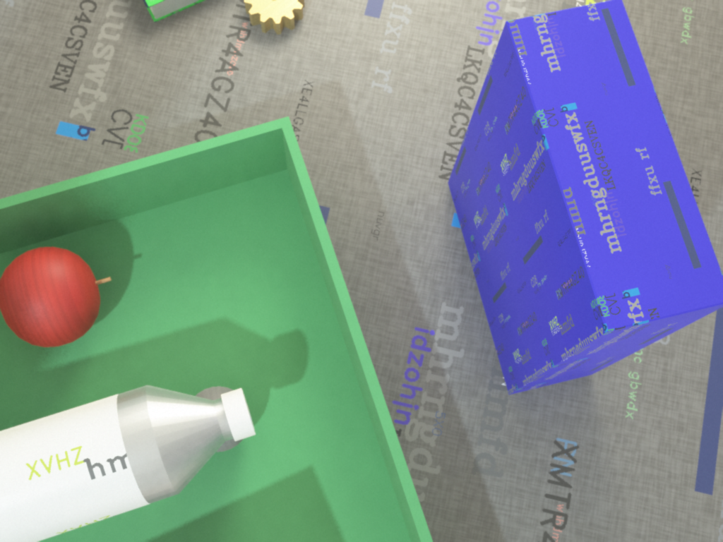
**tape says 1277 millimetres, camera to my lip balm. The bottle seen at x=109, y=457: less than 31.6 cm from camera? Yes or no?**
No

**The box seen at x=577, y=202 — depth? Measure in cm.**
Roughly 40.4 cm

